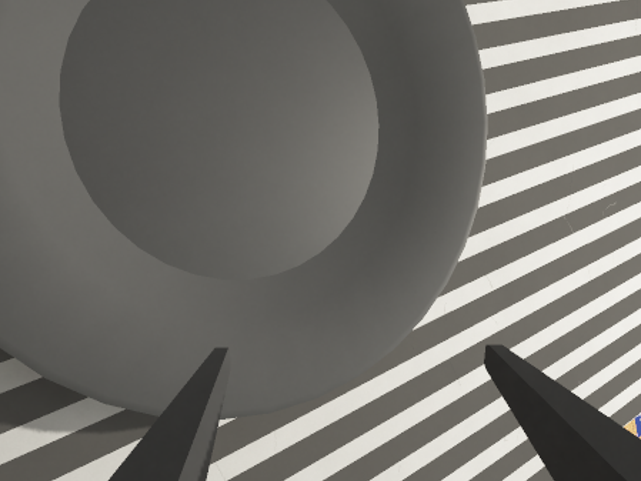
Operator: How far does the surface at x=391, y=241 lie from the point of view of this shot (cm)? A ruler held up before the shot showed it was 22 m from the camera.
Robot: I think there's been a mix-up: it looks like 22 cm, not 22 m.
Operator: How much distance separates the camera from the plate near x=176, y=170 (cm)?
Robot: around 17.6 cm
